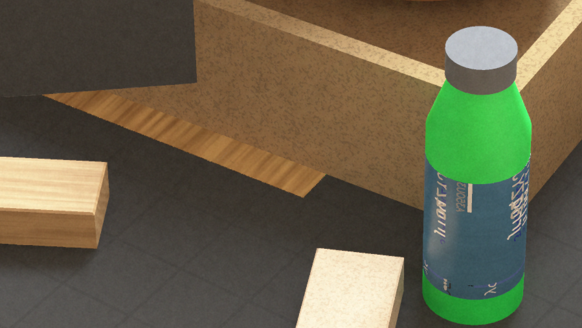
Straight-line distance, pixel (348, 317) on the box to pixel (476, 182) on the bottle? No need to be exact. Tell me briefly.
About 8 cm apart.
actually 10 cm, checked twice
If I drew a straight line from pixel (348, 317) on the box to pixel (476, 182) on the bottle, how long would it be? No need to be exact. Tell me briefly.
Using the given value, 10 cm.
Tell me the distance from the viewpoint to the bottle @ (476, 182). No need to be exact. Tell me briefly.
Depth: 138 cm.
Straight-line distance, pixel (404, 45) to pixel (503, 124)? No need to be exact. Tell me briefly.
It comes to 27 cm.
